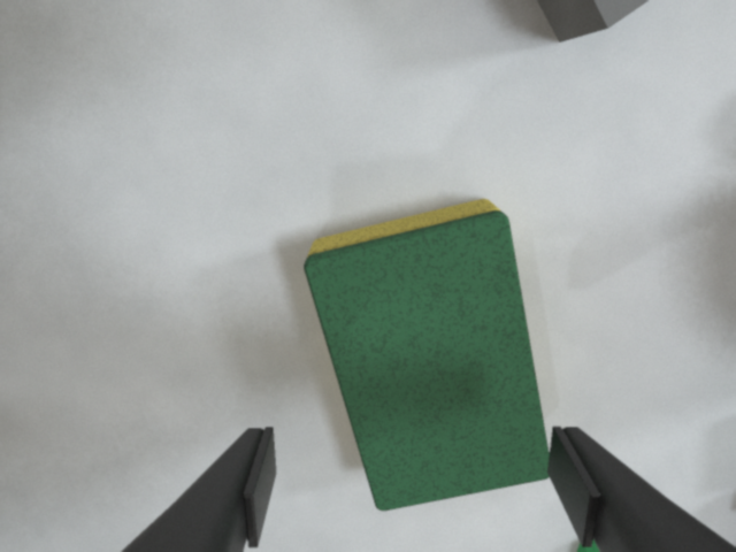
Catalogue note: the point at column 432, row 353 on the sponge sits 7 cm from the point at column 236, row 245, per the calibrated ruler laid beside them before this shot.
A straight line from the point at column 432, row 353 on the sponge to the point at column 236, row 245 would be 7 cm long.
